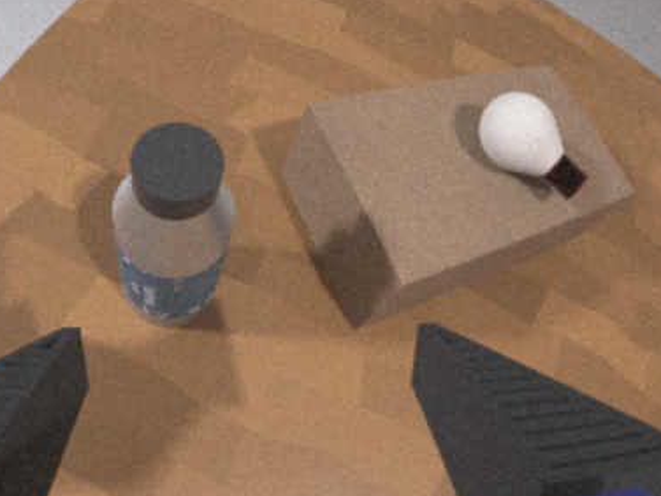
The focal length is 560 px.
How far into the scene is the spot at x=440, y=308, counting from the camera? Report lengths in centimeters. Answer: Roughly 30 cm.
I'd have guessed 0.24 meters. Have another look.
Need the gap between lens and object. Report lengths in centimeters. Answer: Roughly 30 cm.
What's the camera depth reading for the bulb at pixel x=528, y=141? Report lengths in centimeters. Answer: Roughly 24 cm.
